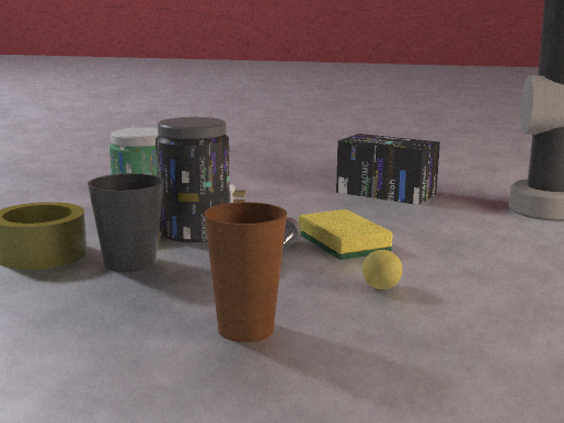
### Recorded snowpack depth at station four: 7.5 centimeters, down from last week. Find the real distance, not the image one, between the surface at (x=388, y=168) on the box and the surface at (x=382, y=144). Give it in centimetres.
3.6

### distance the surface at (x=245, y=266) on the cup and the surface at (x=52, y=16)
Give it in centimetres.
358.3

